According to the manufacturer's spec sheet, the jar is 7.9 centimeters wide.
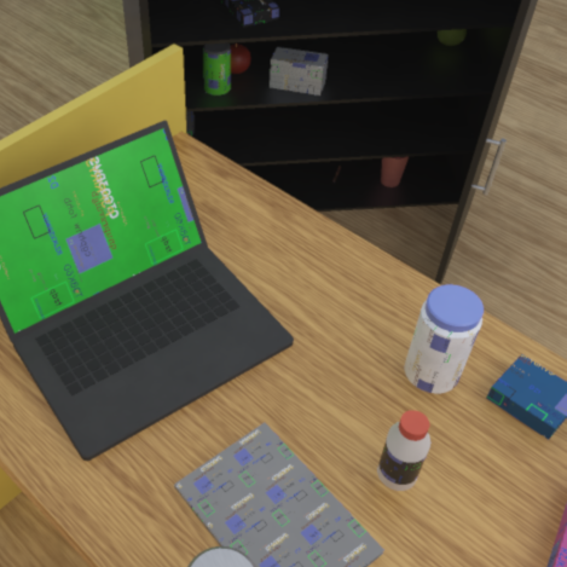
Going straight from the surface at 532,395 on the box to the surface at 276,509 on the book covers 40.6 centimeters.
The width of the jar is 7.9 centimeters.
